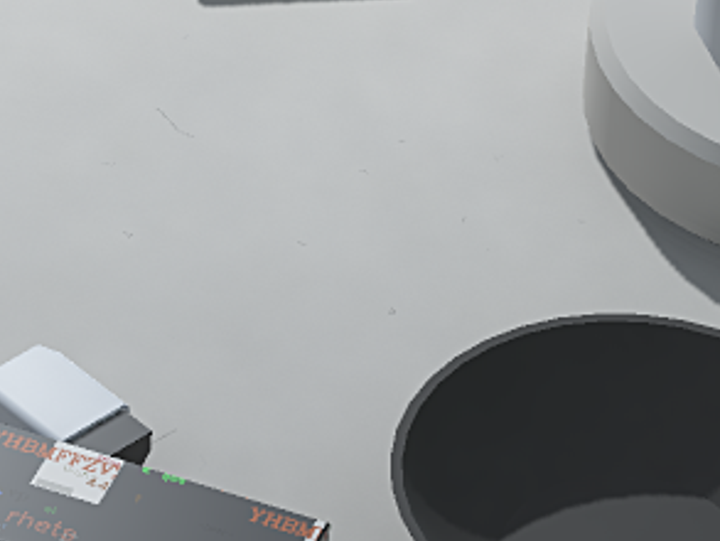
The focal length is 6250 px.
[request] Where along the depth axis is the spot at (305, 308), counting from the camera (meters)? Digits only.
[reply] 1.7
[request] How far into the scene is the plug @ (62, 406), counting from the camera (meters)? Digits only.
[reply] 1.65
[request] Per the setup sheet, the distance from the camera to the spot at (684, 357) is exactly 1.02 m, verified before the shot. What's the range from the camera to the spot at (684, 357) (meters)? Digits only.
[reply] 1.02
